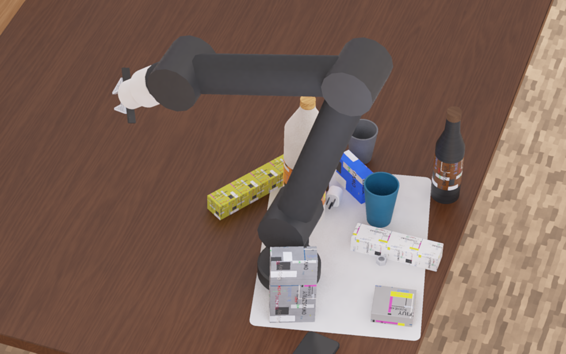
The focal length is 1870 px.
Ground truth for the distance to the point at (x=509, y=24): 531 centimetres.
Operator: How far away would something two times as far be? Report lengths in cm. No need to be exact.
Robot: 1062 centimetres
